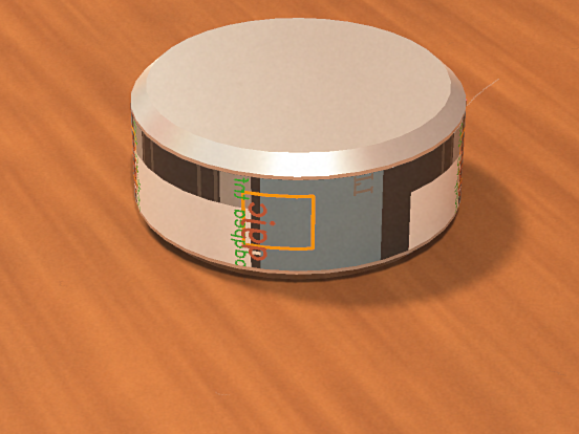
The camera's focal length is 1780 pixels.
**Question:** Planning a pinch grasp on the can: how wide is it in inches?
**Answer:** 3.2

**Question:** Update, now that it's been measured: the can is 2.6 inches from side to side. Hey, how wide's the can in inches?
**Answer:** 2.6

